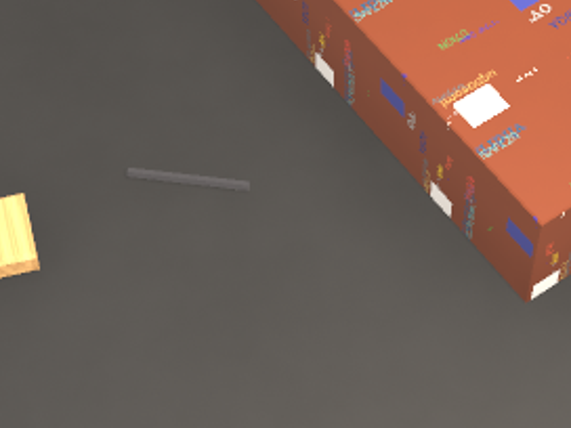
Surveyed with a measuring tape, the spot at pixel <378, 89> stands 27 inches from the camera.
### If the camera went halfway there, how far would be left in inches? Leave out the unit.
13.5

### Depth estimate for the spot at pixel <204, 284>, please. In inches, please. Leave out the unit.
26.7

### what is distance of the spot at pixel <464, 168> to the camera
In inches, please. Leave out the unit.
25.8

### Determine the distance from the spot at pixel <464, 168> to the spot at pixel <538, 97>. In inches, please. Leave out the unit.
1.5

